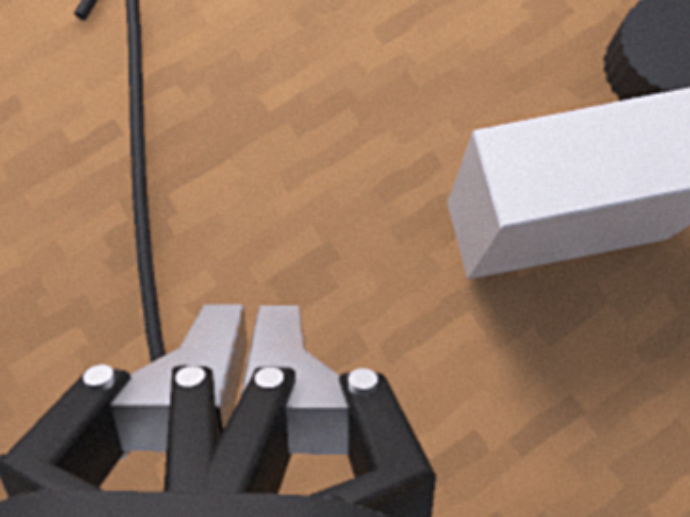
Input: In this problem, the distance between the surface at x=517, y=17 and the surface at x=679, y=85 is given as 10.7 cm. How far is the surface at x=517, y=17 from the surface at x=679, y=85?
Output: 10.7 cm
